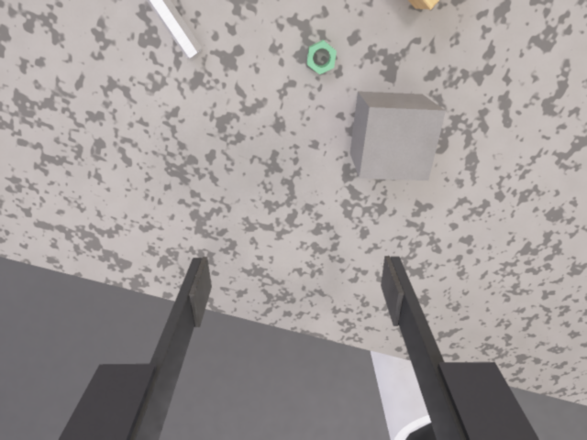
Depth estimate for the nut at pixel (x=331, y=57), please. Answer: About 17.8 centimetres.
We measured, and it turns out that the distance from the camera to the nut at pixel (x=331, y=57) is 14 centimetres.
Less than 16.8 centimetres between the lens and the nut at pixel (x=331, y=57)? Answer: yes
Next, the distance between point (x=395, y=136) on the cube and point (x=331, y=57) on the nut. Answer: I get 3.8 centimetres.
